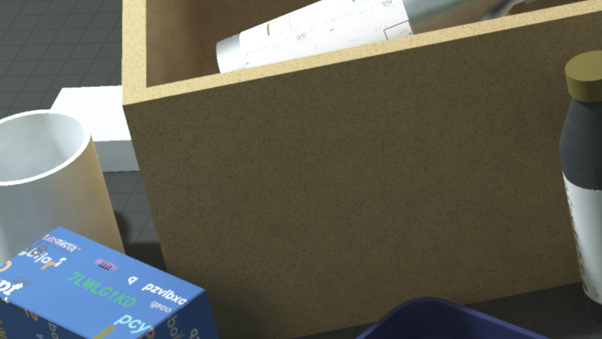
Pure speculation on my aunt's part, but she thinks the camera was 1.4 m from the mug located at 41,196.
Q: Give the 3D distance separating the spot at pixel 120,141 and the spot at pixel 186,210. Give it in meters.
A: Somewhere around 0.23 m.
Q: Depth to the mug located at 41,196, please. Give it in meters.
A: About 1.54 m.
